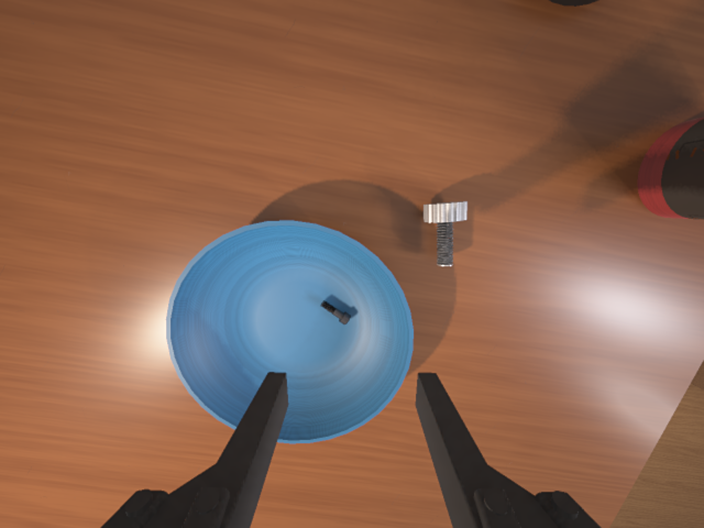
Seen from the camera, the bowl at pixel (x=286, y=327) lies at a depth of 21 centimeters.
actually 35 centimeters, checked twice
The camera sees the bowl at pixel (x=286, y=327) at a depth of 35 centimeters.
